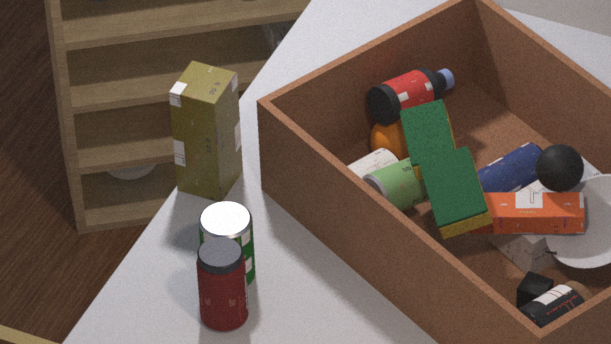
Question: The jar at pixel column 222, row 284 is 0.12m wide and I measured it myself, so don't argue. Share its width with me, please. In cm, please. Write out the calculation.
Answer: Real size = 12.0 cm (as stated)
Answer: 12.0 cm
